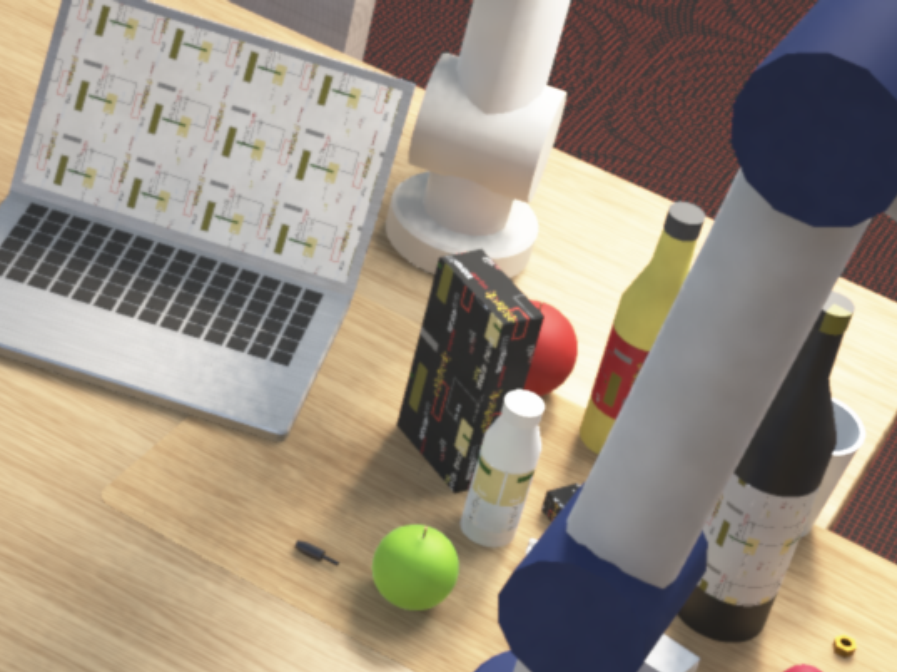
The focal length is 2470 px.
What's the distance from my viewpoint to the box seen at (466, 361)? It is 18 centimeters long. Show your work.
Actual size ≈ 18.0 cm (as stated)
Endpoints: (442, 477), (497, 265)
Size in the image = √((497 - 442)² + (477 - 265)²) = 219 px
Depth = focal length · actual size / size in the image = 2470 · 18.0 / 219 = 203.0 cm
